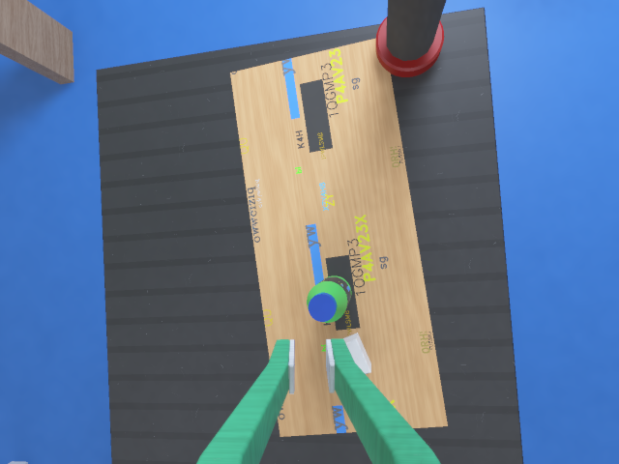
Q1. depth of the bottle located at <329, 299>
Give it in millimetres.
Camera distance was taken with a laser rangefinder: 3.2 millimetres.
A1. That 3.2 millimetres doesn't fit this picture. I'd estimate 405 millimetres.

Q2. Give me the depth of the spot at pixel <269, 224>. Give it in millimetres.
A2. ~552 millimetres

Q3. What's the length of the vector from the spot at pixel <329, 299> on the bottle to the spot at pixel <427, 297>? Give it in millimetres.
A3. ~175 millimetres

